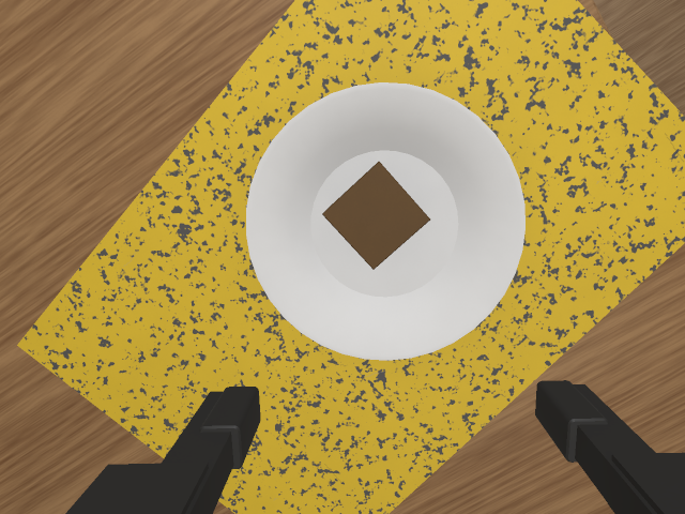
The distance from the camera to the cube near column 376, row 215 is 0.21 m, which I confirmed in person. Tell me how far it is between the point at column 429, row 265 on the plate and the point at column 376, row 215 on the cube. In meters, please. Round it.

approx. 0.06 m

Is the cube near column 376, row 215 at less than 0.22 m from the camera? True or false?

true

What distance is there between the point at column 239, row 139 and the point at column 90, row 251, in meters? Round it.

approx. 0.11 m

